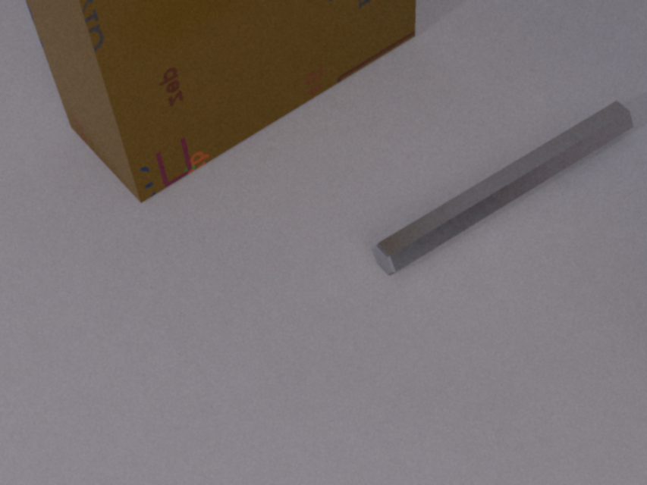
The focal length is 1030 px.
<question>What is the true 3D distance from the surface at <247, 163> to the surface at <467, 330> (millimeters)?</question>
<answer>about 77 mm</answer>
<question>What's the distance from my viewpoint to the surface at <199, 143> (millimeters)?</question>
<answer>about 269 mm</answer>
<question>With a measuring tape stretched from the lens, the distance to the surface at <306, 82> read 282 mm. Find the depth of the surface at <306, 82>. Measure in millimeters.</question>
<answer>282 mm</answer>
